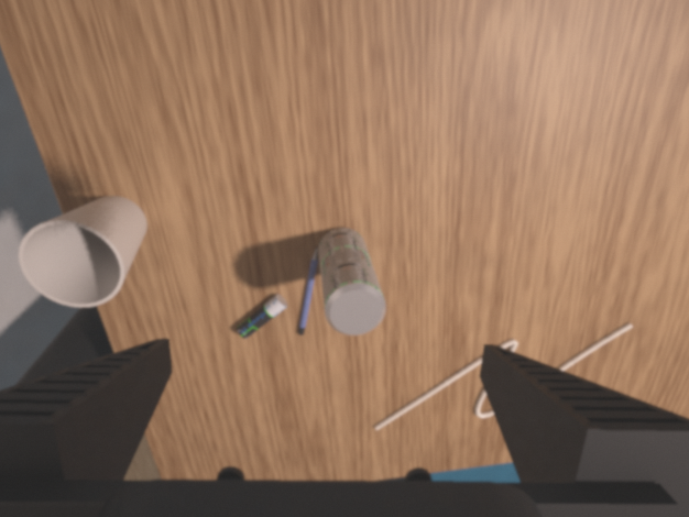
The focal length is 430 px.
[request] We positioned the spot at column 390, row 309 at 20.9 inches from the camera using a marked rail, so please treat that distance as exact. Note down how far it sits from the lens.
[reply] That's given as 20.9 inches.
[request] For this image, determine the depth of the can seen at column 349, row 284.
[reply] 14.2 inches from the camera.
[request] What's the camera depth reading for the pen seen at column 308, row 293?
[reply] That's 19.7 inches.
